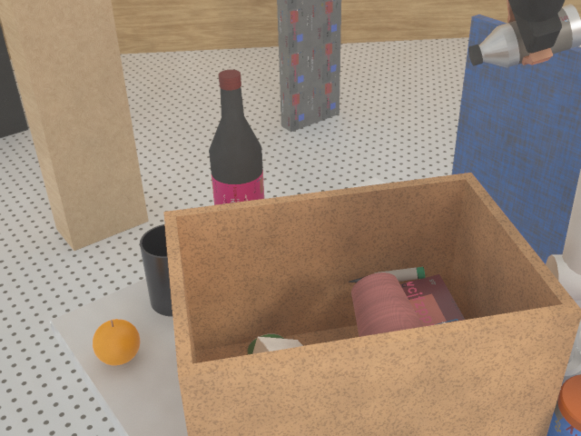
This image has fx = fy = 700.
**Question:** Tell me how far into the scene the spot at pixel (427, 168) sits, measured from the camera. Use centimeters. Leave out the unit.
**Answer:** 259.8

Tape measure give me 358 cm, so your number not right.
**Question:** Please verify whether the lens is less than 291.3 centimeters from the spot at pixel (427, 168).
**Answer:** no

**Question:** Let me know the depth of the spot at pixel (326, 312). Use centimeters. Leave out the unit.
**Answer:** 128.6

